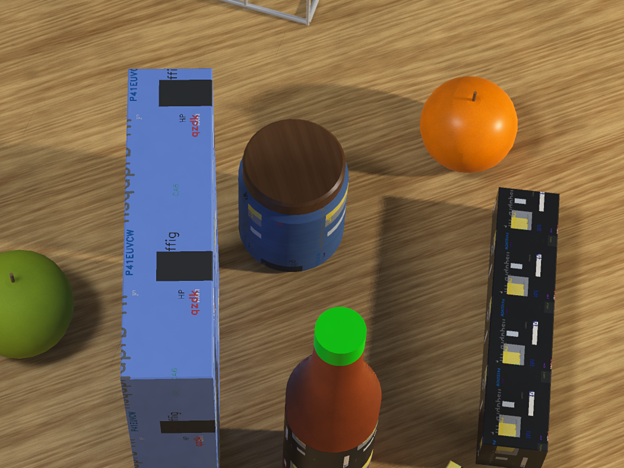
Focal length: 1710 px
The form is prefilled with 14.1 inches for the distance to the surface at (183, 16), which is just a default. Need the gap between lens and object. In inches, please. It's 54.1 inches away.
